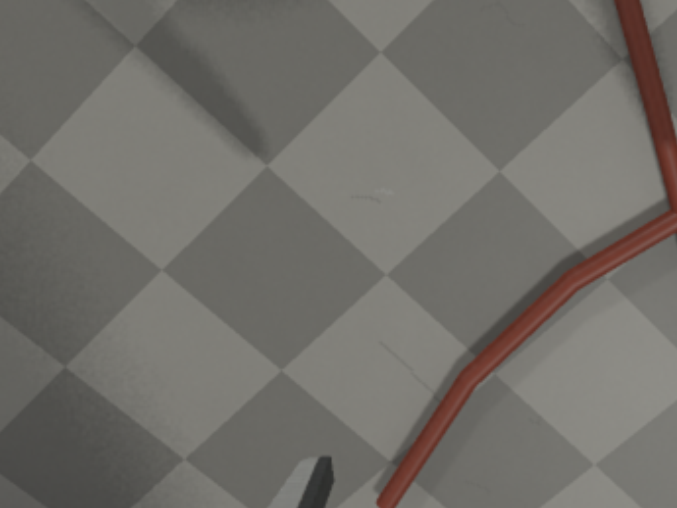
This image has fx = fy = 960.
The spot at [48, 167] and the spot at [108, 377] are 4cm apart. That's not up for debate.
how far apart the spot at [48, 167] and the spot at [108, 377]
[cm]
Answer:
4 centimeters
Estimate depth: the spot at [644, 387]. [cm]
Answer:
17 centimeters
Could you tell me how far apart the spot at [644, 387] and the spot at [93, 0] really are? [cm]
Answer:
11.4 centimeters
